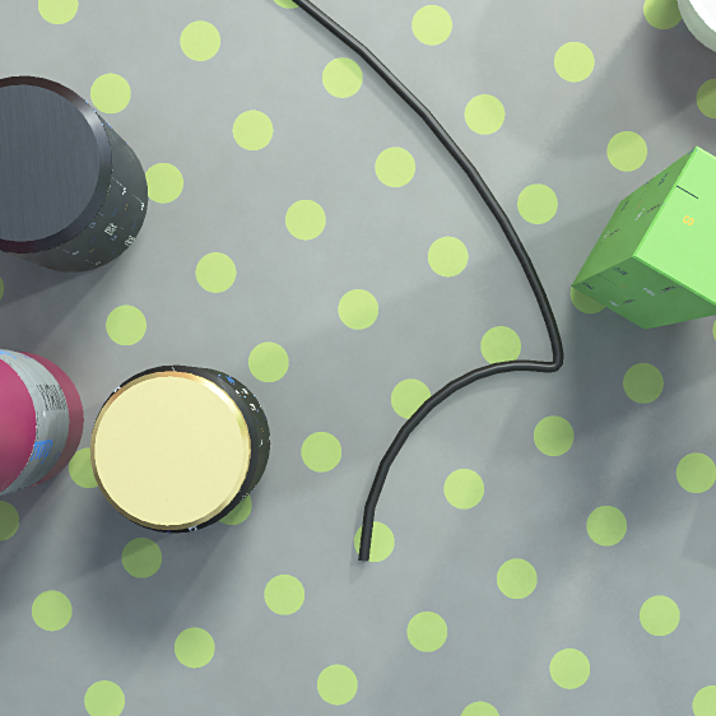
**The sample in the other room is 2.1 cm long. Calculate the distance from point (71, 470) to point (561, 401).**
Measured point to point, point (71, 470) and point (561, 401) are 21.5 cm apart.

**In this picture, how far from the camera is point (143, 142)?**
The camera is separated from point (143, 142) by 79.7 cm.

